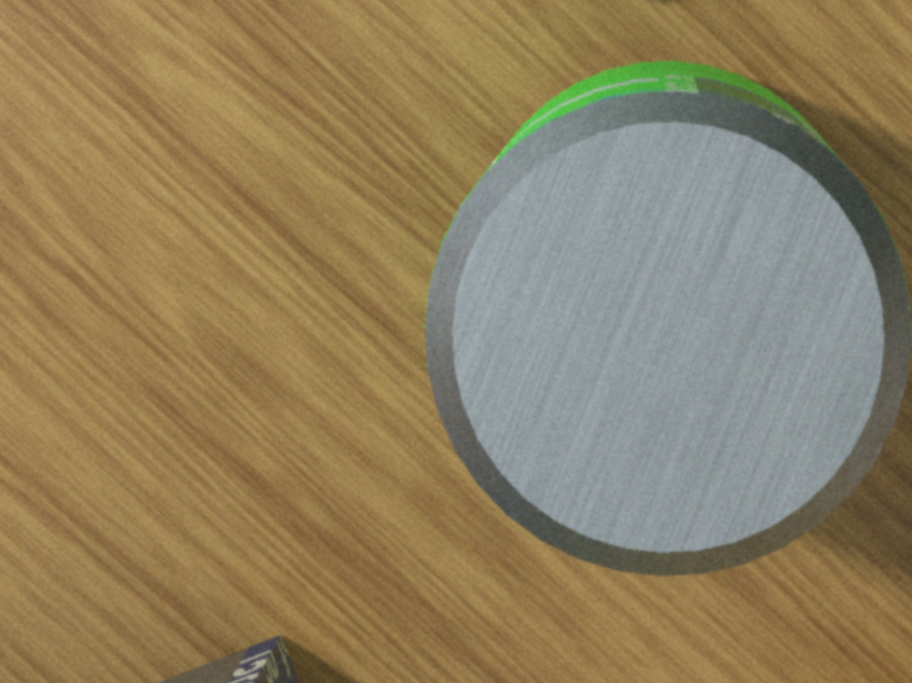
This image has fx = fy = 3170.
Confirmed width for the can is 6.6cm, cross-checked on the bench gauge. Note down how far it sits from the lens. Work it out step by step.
Real span ≈ 6.6 cm (from the question)
Edge pixels: (488, 496), (842, 162)
Apparent span = √((842 − 488)² + (496 − 162)²) = 487 px
Depth = focal length × real span ÷ apparent span = 3170 × 6.6 ÷ 487 = 43.0 cm
